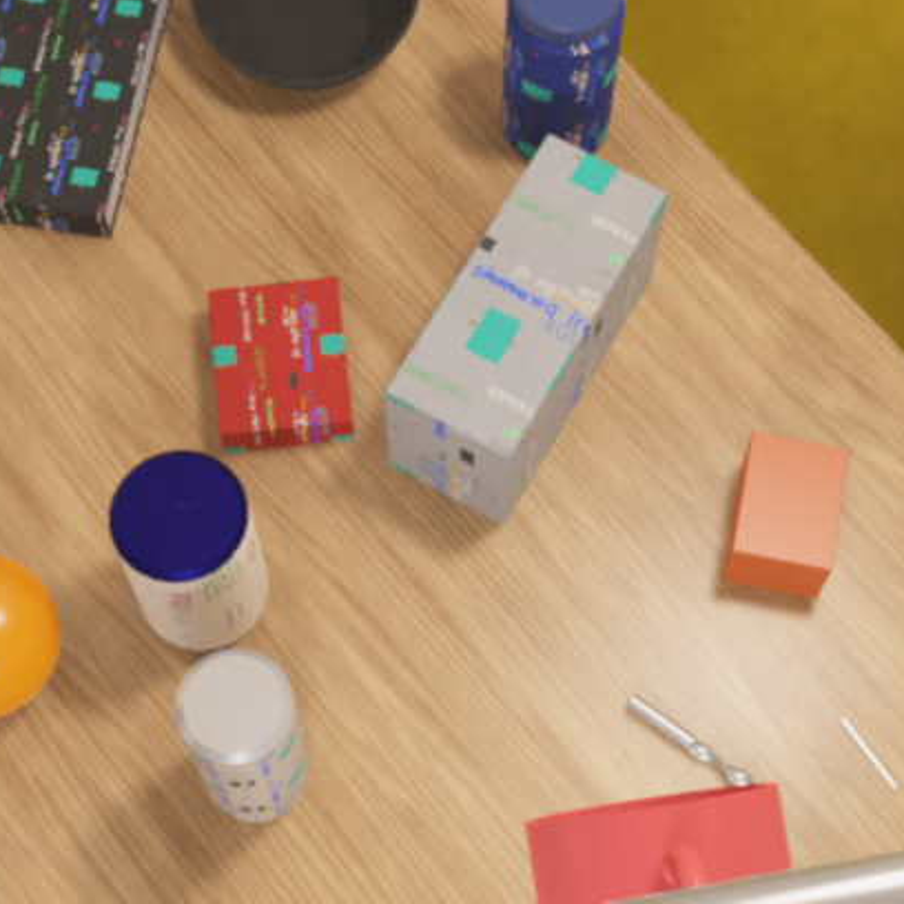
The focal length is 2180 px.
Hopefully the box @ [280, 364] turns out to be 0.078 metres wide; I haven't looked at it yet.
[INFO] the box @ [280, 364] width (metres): 0.069
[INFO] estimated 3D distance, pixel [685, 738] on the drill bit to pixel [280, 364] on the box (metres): 0.286
